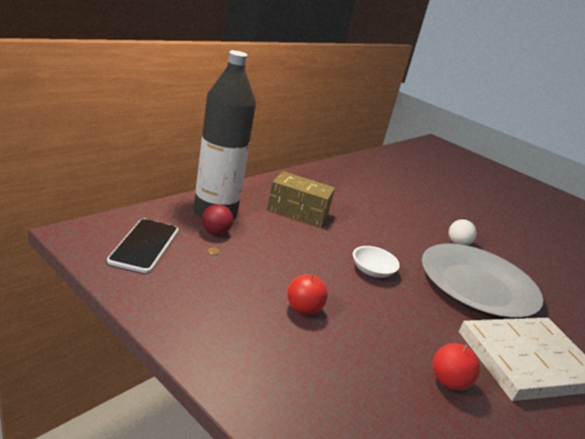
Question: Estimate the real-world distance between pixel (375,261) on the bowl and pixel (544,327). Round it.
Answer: 31 cm or so.

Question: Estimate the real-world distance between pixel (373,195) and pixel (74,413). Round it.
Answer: roughly 100 cm

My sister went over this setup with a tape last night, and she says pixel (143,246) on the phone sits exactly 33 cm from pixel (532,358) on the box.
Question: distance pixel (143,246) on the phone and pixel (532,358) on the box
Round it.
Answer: 33 cm

